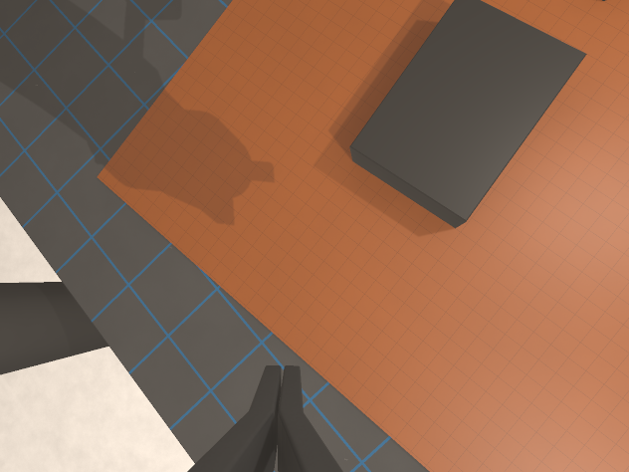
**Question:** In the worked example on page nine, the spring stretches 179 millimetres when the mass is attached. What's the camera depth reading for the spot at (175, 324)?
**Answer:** 300 millimetres

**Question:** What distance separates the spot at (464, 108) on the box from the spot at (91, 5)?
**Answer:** 351 millimetres

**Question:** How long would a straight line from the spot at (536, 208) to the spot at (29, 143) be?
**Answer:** 433 millimetres

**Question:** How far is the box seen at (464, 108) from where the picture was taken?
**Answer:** 243 millimetres

